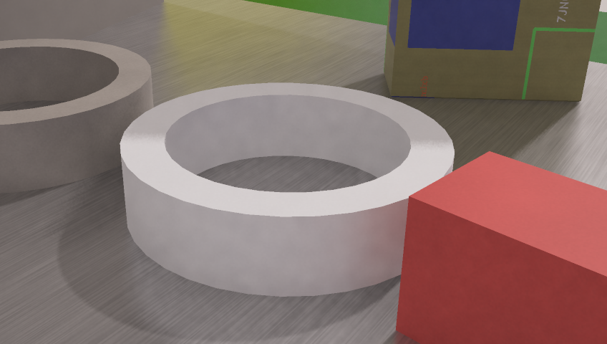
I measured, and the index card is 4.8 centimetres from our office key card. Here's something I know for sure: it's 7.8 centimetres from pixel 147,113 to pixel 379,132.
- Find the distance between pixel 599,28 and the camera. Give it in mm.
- ~3975 millimeters
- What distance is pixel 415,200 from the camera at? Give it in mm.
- ~163 millimeters
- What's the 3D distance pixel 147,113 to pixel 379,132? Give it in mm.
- 78 millimeters
